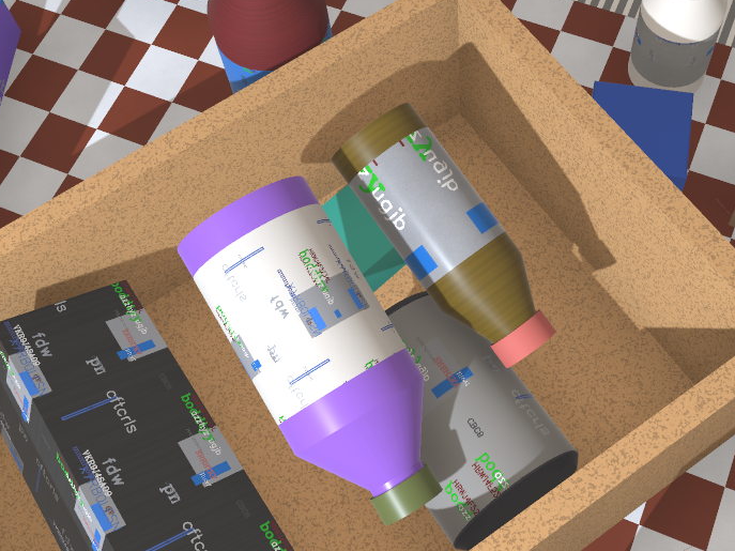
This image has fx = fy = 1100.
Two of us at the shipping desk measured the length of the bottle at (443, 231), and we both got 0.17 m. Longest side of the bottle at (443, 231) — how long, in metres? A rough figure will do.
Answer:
0.17 m.
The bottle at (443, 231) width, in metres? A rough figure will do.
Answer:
0.06 m.
